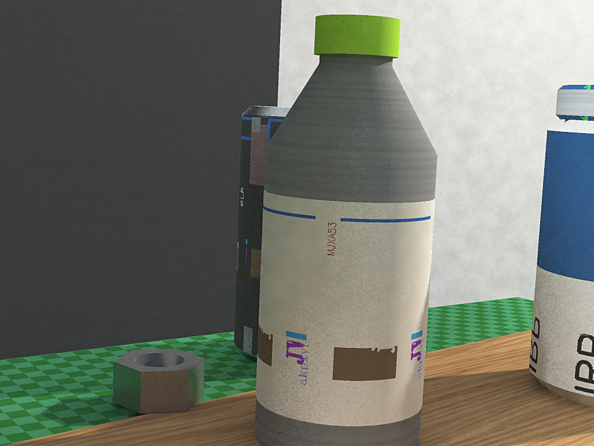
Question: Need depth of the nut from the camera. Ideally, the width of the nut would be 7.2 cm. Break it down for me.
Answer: Actual span: about 3.6 cm
Edges: (113, 381), (203, 381)
Span in the image = 203 - 113 = 90 px
Focal length: about 940 px
Distance = focal length * actual span / span in the image = 940 * 3.6 / 90 = 37.6 cm
